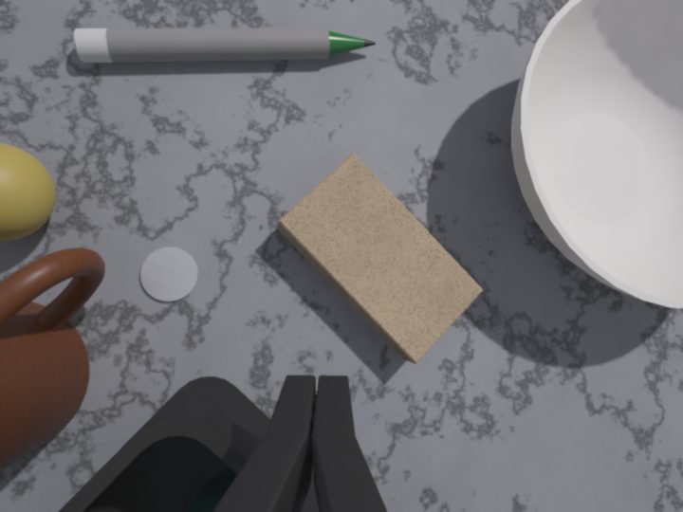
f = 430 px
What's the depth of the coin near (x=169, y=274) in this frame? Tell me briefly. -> Close to 20 cm.
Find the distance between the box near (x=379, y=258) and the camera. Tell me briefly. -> 19.9 cm or so.
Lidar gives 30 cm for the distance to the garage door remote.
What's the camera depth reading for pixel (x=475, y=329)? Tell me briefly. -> Roughly 22.5 cm from the viewpoint.
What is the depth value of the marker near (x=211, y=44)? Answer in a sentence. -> Its depth is about 20.3 cm.
